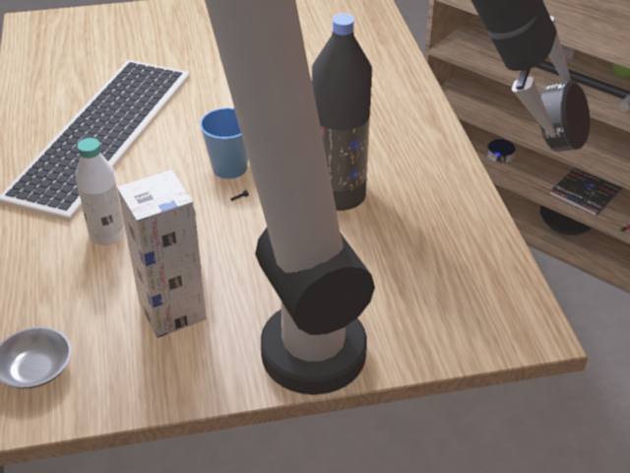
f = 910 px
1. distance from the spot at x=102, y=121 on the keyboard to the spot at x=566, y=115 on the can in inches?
32.7 in
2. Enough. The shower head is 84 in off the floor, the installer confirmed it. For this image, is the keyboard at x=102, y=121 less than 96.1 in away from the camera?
Yes
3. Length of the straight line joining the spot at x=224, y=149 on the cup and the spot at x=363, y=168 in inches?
8.8 in
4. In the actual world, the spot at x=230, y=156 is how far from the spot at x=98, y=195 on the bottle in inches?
9.3 in
